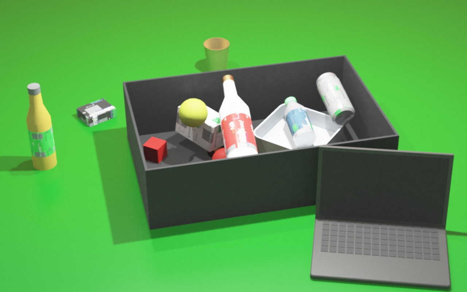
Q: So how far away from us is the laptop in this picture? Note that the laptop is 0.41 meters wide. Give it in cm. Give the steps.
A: Actual size ≈ 41.0 cm (from the question)
Endpoints: (315, 213), (446, 221)
Apparent size = √((446 − 315)² + (221 − 213)²) = 131 px
Focal length ≈ 950 px
Distance = focal length × actual size / apparent size = 950 × 41.0 / 131 = 297.3 cm
